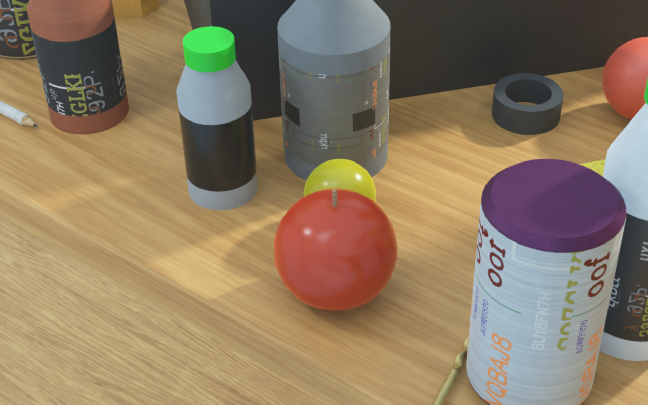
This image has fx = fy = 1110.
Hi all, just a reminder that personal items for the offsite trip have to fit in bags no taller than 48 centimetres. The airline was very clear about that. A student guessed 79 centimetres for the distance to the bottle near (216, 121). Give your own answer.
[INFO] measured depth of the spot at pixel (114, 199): 71 centimetres.
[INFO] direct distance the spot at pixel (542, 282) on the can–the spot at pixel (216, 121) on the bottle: 24 centimetres.
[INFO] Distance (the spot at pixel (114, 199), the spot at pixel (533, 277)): 31 centimetres.
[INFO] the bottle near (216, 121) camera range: 65 centimetres.
